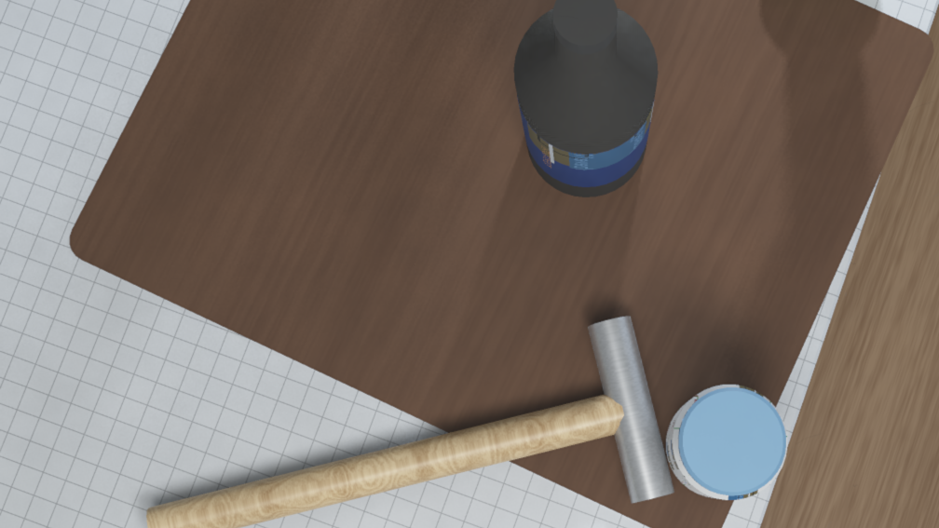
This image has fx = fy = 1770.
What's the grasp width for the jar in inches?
2.7 inches

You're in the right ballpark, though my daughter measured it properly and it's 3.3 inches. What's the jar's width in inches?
3.3 inches

